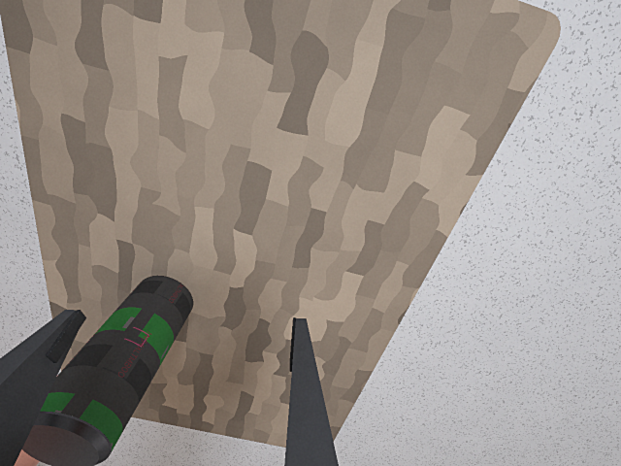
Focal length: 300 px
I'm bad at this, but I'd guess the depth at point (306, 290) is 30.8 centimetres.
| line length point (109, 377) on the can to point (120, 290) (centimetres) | 12.1 |
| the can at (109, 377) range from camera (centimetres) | 18.8 |
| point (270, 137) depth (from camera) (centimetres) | 21.7 |
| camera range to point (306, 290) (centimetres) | 28 |
